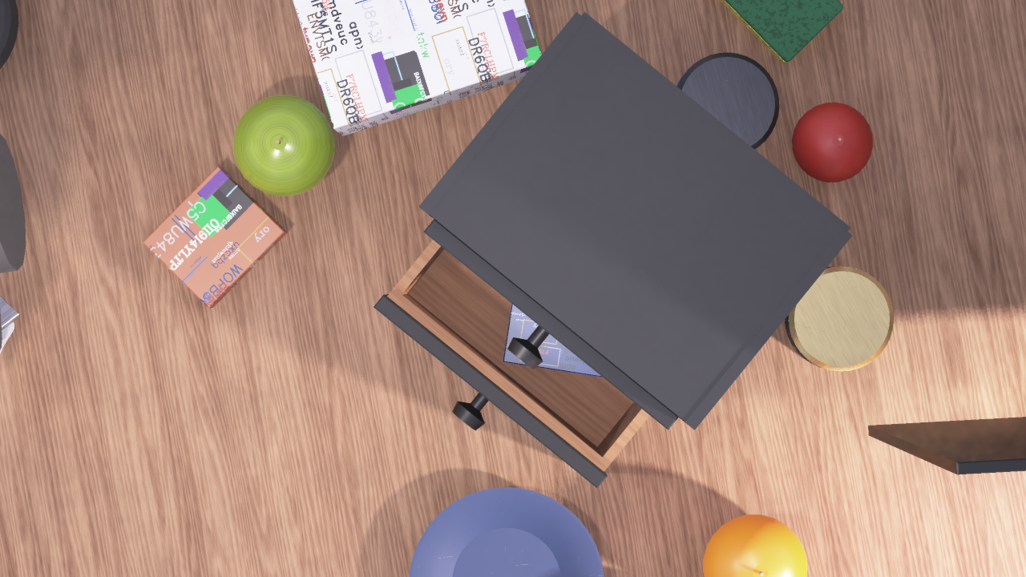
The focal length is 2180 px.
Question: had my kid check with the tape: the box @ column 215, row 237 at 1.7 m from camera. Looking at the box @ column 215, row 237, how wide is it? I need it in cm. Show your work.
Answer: Depth ≈ 170.0 cm (given)
Edge pixels: (176, 275), (253, 198)
Span in the image = √((253 − 176)² + (275 − 198)²) = 109 px
True span = depth × span in the image / focal length = 170.0 × 109 / 2180 = 8.5 cm
